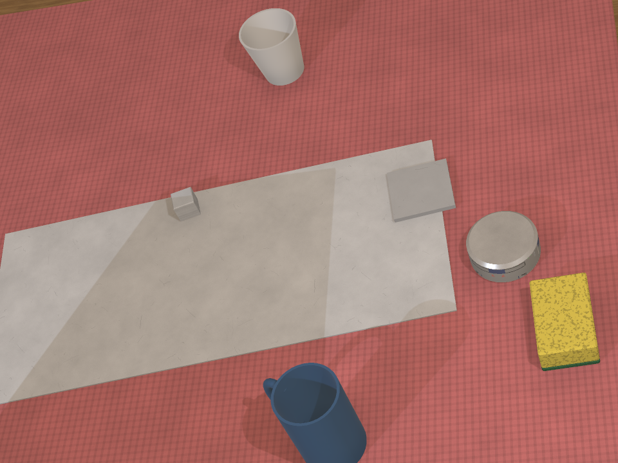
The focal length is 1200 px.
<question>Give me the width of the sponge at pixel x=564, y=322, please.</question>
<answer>approx. 0.06 meters</answer>
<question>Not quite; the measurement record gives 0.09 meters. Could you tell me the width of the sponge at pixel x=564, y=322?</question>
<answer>0.09 meters</answer>
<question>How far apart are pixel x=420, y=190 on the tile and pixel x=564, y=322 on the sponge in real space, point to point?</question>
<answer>approx. 0.41 meters</answer>
